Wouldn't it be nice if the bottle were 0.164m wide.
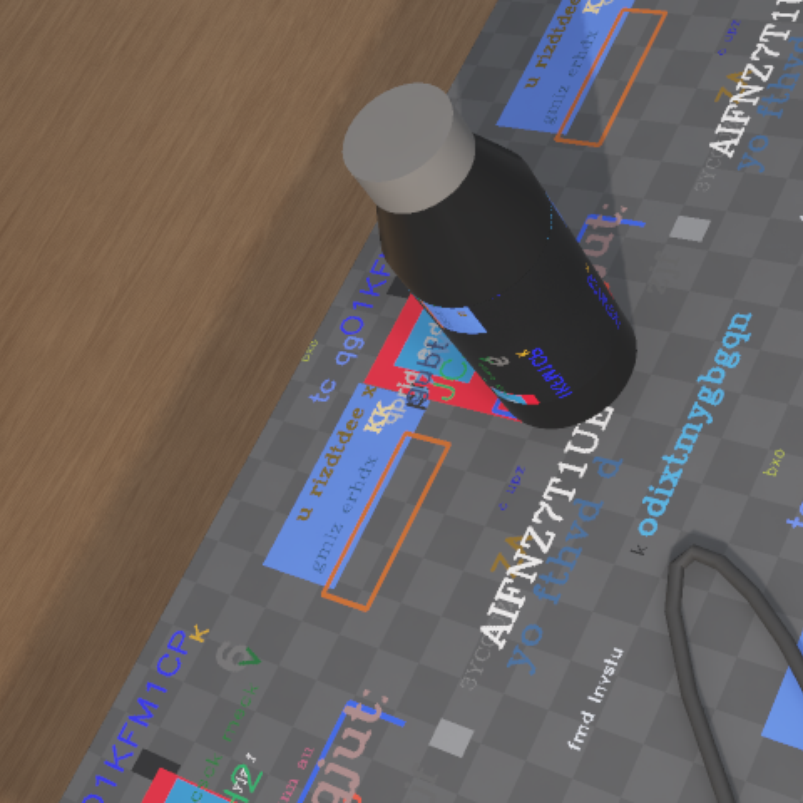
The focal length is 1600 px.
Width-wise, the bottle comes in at 0.043m.
